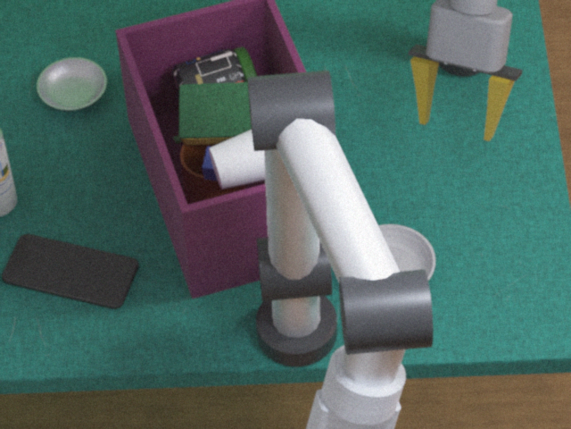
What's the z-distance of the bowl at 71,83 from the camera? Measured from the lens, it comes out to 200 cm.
200 cm
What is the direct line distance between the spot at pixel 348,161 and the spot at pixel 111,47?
31 cm
